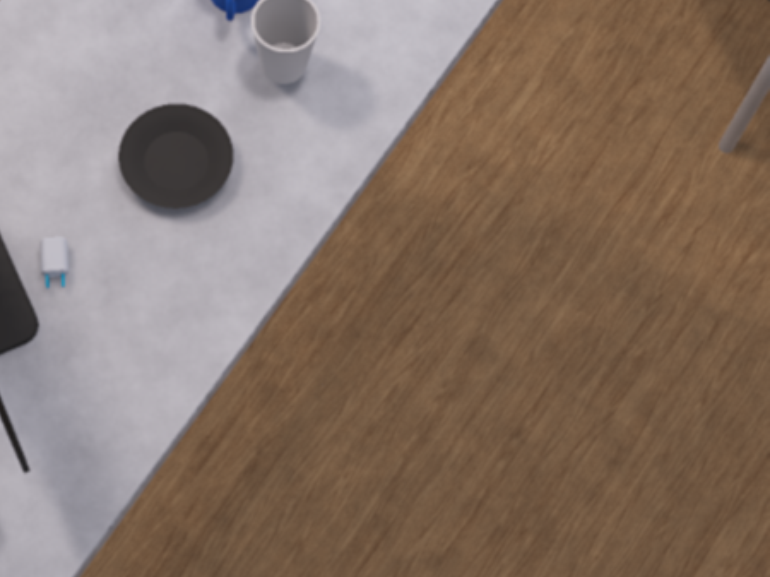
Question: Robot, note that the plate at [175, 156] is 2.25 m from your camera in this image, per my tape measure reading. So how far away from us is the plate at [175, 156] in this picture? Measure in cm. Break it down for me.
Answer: Distance from the camera: about 225.0 cm (given)
So the depth is 225.0 cm.
